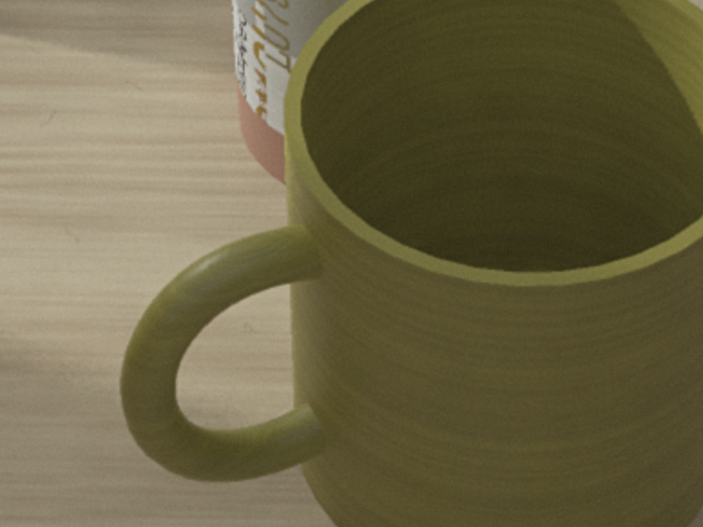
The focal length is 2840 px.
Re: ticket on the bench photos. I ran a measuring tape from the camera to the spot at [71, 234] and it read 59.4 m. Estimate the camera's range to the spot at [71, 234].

Roughly 59.4 centimetres. The 59.4 m figure must have the wrong number or unit.

